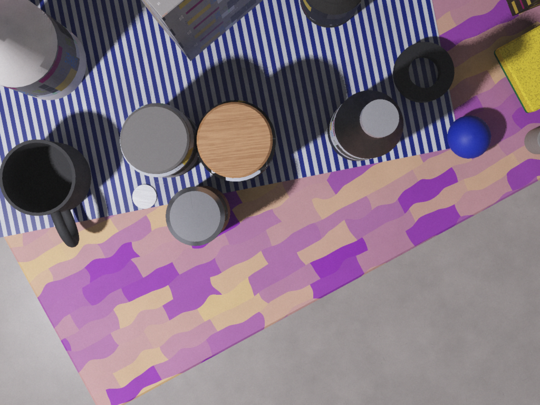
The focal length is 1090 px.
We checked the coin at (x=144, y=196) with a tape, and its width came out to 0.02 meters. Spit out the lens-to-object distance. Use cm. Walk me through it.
Actual size ≈ 2.0 cm (your figure)
Opposite edges: (132, 196), (156, 196)
Size in pixels = 156 − 132 = 24 px
Depth = focal length × actual size ÷ size in pixels = 1090 × 2.0 ÷ 24 = 90.8 cm
